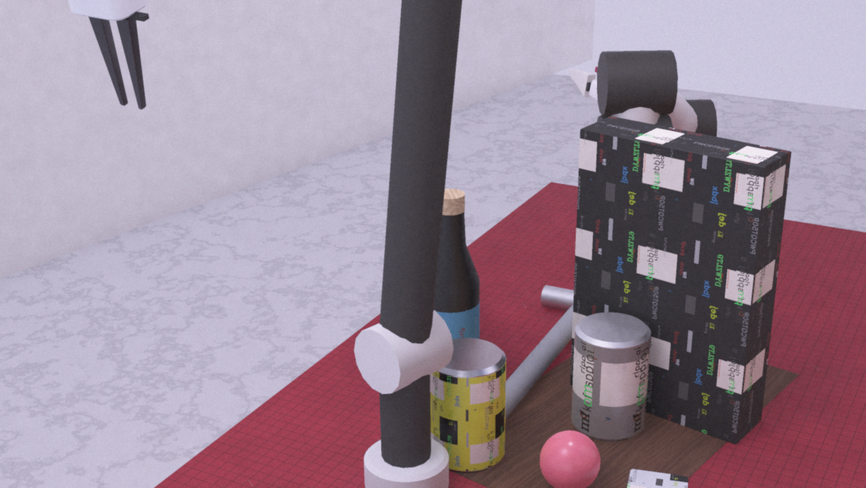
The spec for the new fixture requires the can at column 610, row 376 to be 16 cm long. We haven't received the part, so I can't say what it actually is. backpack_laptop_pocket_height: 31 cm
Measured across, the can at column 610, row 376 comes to 7.2 cm.
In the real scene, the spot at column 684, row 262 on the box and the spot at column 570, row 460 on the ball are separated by 22.5 cm, point to point.
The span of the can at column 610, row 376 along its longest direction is 12.6 cm.
